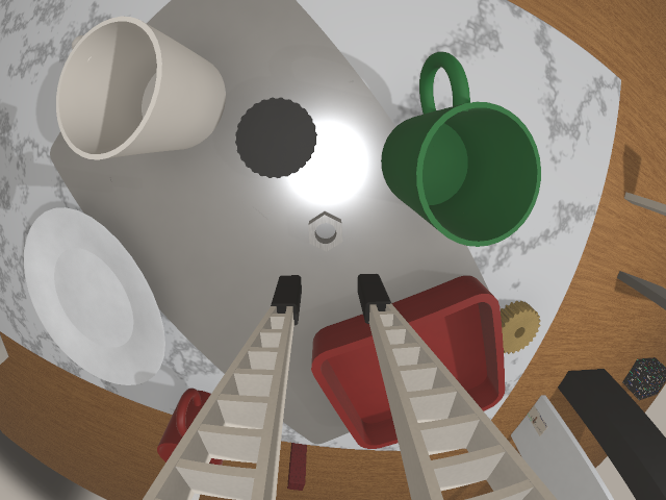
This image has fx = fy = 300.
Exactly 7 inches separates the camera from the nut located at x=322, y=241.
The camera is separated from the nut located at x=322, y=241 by 7 inches.
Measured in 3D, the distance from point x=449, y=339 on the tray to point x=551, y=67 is 8 inches.
